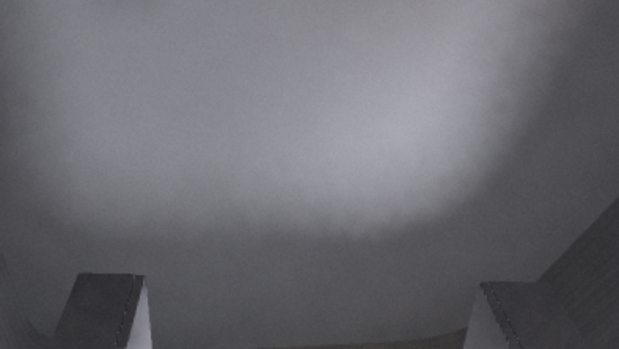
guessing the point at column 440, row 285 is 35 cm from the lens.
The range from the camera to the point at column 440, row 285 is 25 cm.
